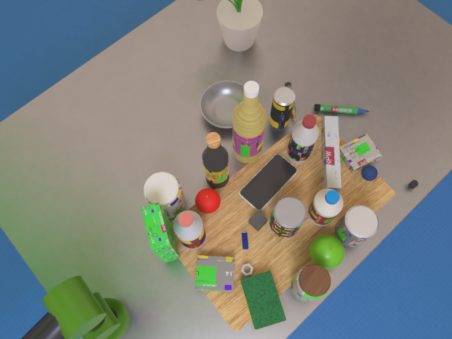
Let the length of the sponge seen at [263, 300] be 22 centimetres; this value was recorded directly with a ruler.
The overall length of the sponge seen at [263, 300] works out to 22 centimetres.
